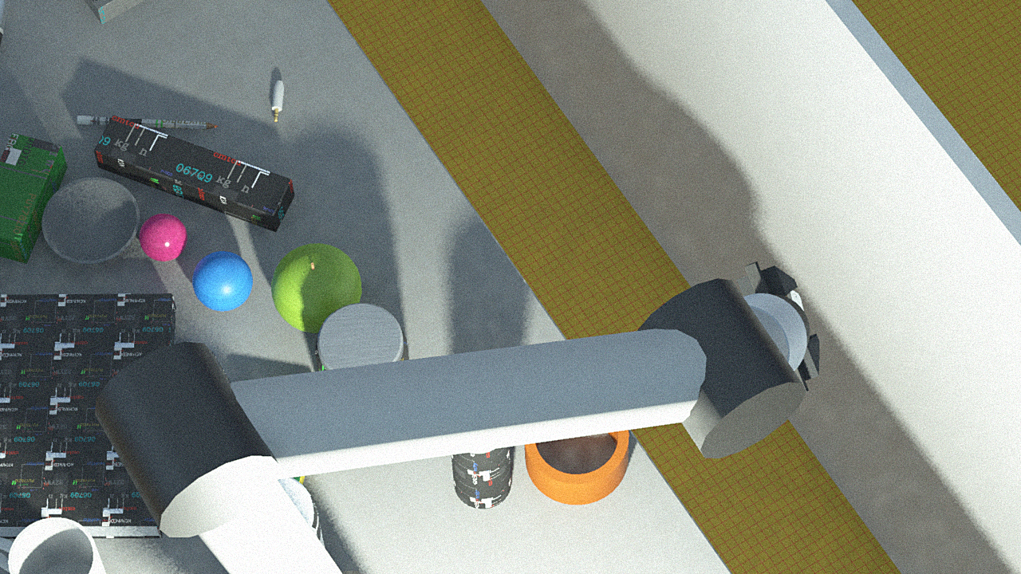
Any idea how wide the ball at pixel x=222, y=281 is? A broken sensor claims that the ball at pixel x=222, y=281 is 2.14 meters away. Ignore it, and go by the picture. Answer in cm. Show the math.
Distance ≈ 291.5 cm
Opposite edges: (192, 281), (252, 281)
Span in the image = 252 - 192 = 60 px
Focal length ≈ 3120 px
True span = distance × span in the image / focal length = 291.5 × 60 / 3120 = 5.6 cm
